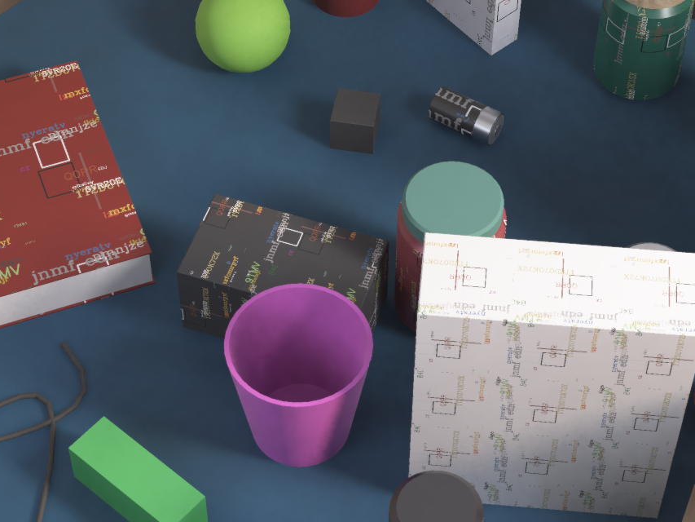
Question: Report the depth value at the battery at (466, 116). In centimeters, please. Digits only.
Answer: 143

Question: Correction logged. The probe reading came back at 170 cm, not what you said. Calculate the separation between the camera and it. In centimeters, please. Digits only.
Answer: 170

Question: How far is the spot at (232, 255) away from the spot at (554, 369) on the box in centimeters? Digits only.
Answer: 31.3

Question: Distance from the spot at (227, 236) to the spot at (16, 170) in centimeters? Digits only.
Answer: 20.5

